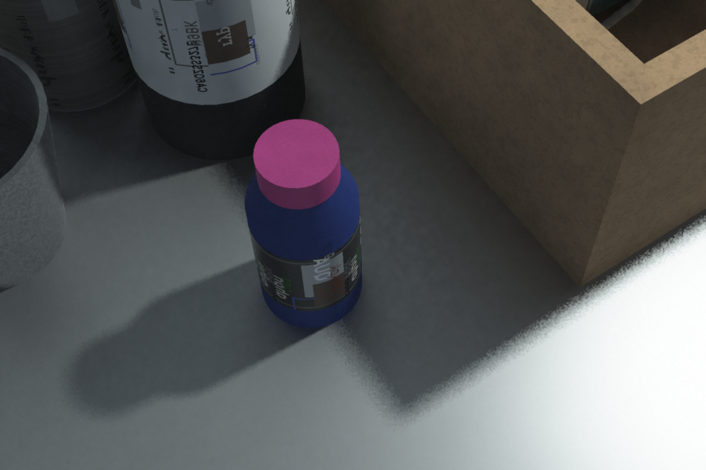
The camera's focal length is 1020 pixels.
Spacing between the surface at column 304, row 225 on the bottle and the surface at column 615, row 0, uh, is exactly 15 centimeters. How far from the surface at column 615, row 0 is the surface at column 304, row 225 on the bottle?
15 centimeters

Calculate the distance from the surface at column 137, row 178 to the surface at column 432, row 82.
roughly 10.2 centimeters

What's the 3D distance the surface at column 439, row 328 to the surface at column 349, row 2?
roughly 12.5 centimeters

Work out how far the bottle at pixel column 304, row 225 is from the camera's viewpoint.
roughly 26.4 centimeters

